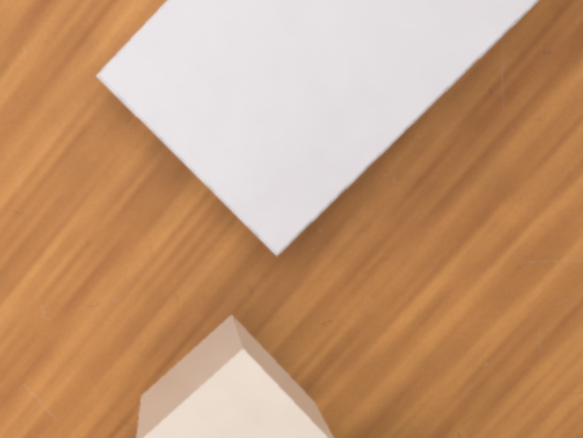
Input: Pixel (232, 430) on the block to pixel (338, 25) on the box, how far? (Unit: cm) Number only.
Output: 10.8
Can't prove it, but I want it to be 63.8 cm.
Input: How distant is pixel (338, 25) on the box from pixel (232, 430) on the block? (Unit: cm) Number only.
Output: 10.8
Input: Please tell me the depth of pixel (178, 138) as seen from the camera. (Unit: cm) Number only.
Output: 20.3
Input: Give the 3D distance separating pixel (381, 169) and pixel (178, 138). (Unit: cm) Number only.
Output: 6.5
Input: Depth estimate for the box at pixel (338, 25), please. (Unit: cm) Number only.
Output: 20.6
